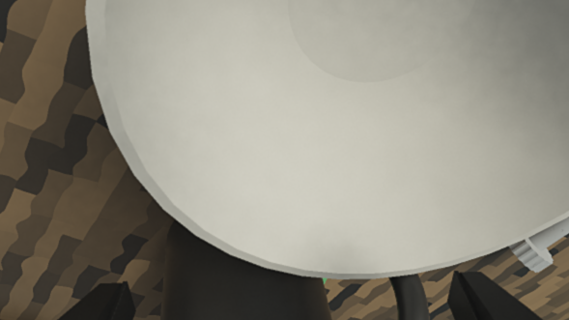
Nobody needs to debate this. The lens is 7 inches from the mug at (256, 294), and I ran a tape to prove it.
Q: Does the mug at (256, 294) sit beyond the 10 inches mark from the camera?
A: no
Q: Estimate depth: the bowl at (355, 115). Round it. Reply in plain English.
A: The bowl at (355, 115) is at a depth of 7 inches.
